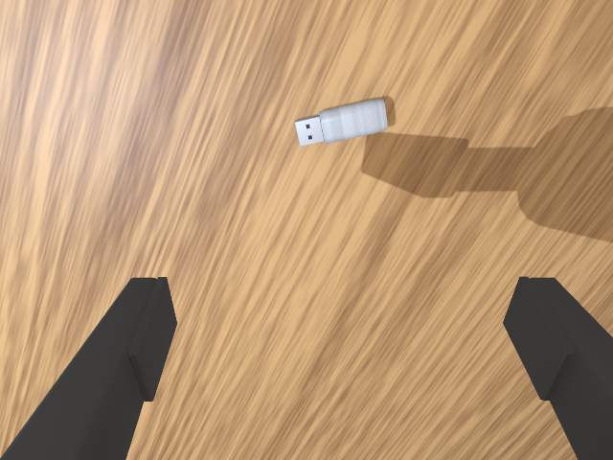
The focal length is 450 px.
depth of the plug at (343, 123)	20.8cm.
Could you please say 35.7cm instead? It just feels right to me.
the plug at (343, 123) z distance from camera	20.8cm.
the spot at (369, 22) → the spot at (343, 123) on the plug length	4.5cm.
